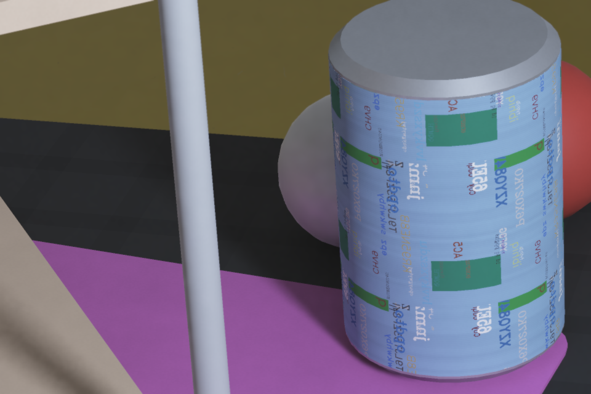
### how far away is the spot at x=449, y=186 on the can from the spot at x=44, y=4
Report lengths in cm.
I get 17.6 cm.

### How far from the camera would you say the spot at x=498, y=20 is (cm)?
The camera is 86.7 cm from the spot at x=498, y=20.

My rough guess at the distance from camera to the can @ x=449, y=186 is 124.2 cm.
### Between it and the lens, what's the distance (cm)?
The camera is 84.5 cm from the can @ x=449, y=186.

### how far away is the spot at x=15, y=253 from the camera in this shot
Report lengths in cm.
It's roughly 95.9 cm from the lens.

